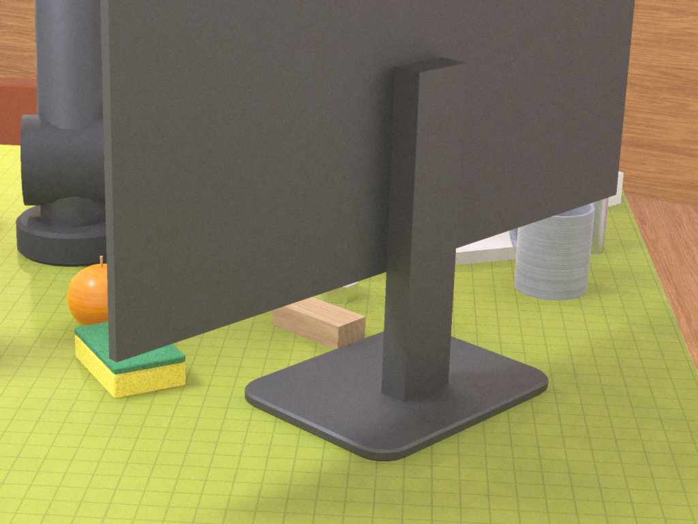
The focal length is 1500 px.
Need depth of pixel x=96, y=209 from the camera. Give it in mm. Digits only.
1526

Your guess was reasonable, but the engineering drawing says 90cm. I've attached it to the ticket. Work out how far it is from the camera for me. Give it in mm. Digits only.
900

